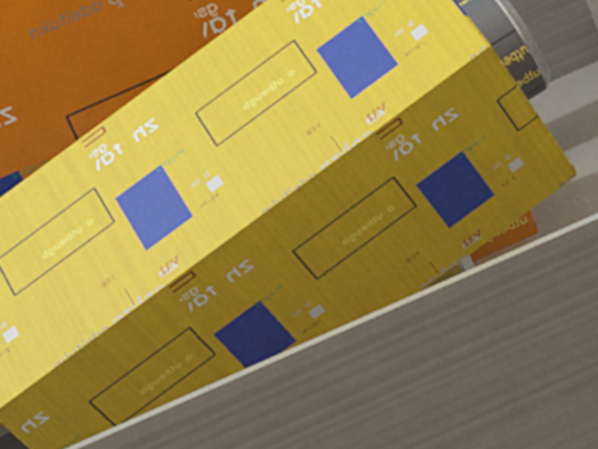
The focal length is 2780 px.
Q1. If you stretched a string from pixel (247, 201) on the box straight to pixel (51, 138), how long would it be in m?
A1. 0.251m

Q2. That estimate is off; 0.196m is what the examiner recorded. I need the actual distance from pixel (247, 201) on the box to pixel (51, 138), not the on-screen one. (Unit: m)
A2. 0.196m

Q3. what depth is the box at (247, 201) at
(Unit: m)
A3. 0.65m

